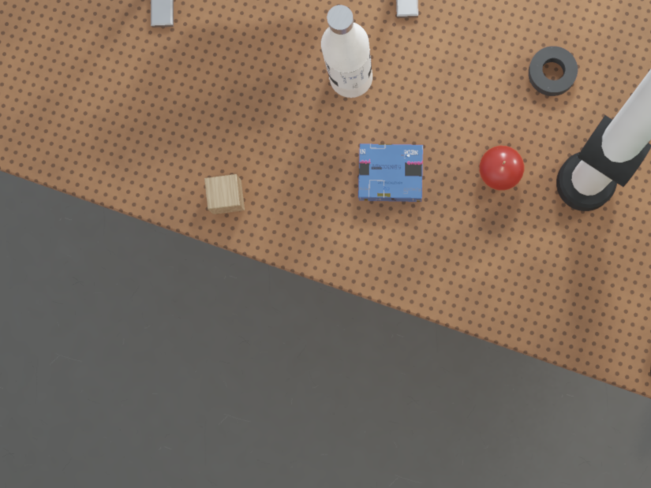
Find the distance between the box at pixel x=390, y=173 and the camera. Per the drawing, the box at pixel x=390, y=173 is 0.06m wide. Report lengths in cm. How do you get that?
Real span = 6.0 cm (as stated)
Edges: (359, 172), (421, 173)
Apparent span = √((421 - 359)² + (173 - 172)²) = 62 px
Focal length ≈ 990 px
Distance from the camera = focal length × real span / apparent span = 990 × 6.0 / 62 = 95.8 cm
